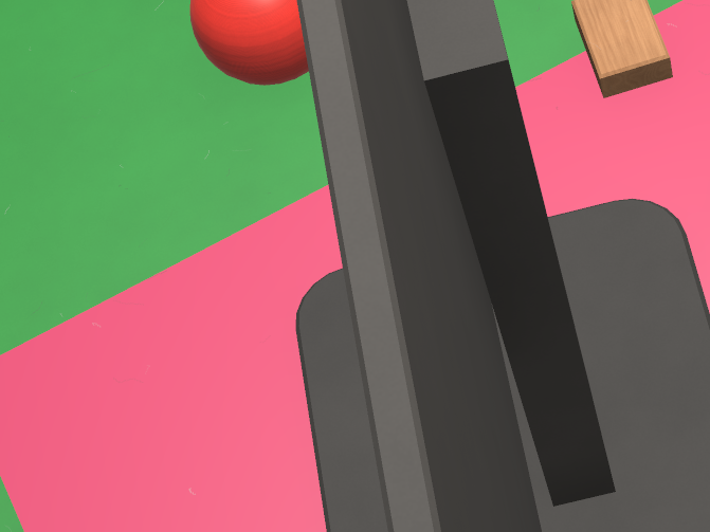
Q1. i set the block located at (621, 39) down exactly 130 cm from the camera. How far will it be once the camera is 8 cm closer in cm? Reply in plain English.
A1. It works out to 122 cm.

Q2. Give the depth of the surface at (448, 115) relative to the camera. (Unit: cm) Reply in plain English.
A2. The depth is 86.6 cm.

